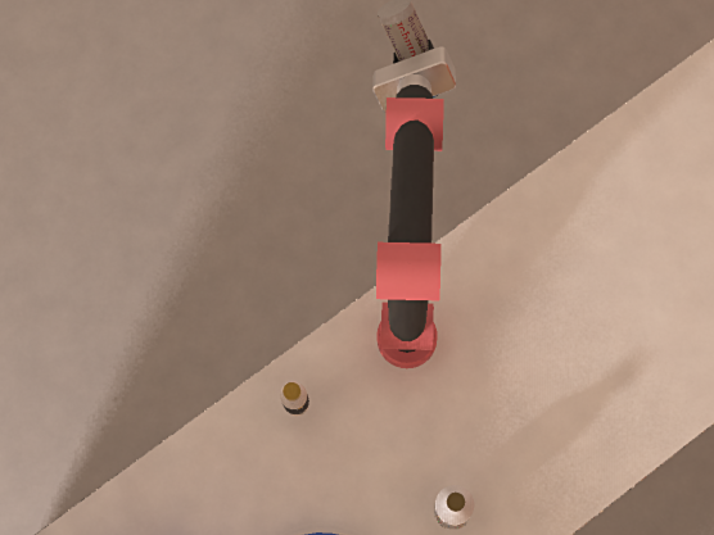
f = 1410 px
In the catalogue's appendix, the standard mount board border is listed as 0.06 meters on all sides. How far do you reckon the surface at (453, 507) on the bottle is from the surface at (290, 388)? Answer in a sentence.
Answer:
I get 0.34 meters.
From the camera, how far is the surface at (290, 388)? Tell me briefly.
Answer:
2.36 meters, roughly.
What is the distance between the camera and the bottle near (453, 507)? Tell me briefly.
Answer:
2.27 meters, roughly.
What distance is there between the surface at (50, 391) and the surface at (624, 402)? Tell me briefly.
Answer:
1.38 meters
